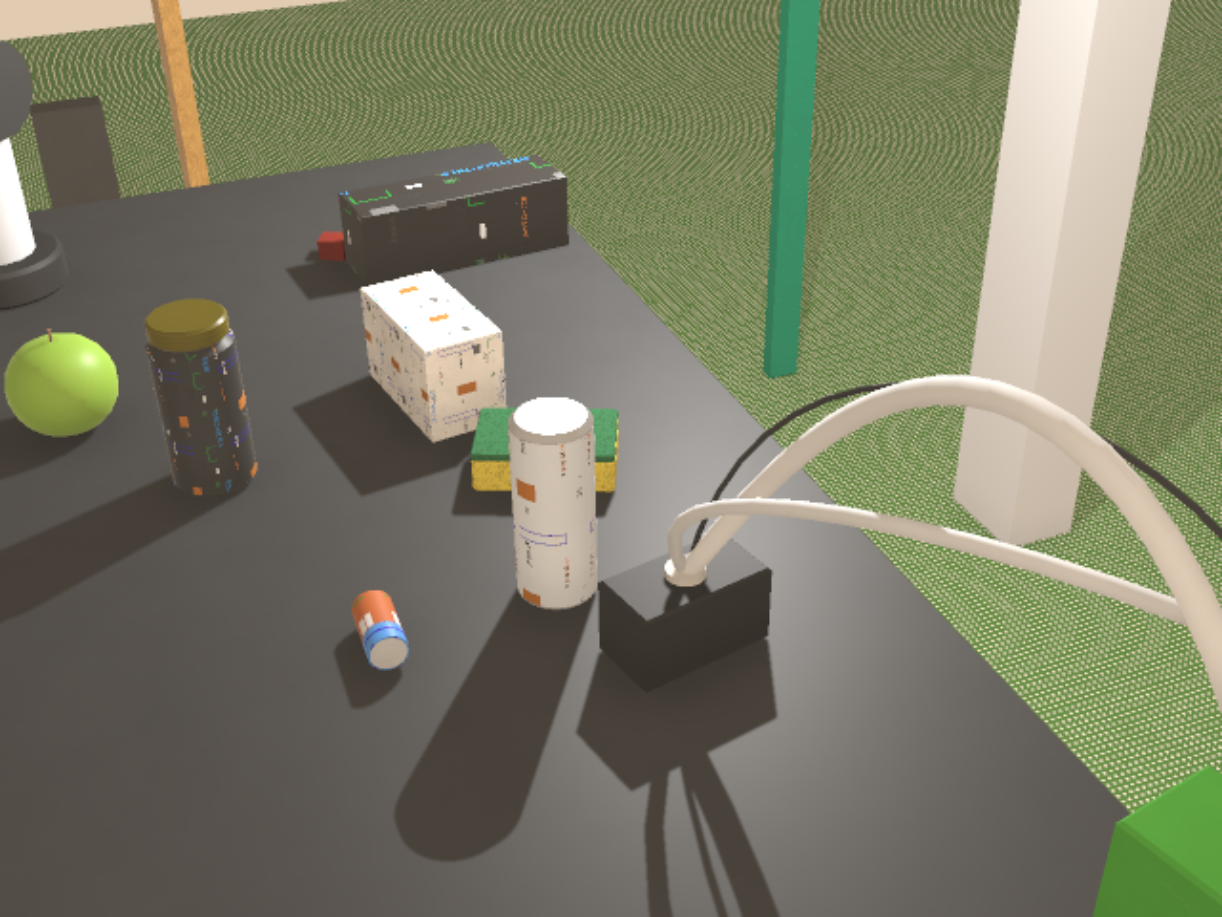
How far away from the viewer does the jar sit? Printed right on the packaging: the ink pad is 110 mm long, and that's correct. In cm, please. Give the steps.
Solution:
Real span ~ 14.3 cm
Endpoints: (181, 301), (220, 496)
Span in pixels = sqrt((220 - 181)**2 + (496 - 301)**2) = 199 px
Focal length ~ 1460 px
Distance = focal length * real span / span in pixels = 1460 * 14.3 / 199 = 104.9 cm
